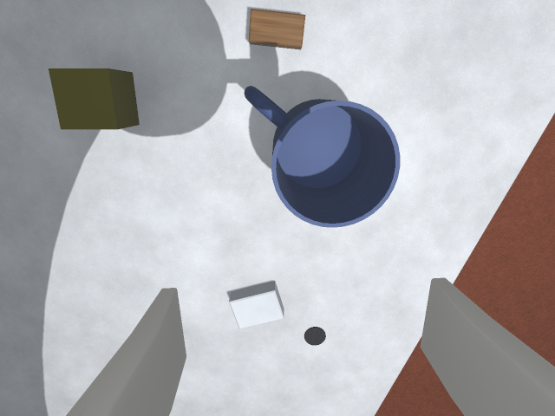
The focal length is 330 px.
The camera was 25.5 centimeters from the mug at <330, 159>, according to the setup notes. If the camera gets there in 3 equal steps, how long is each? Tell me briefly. Going by the figure you gave, it's 8.5 centimeters.
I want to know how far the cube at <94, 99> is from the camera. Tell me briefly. 20.9 centimeters from the camera.
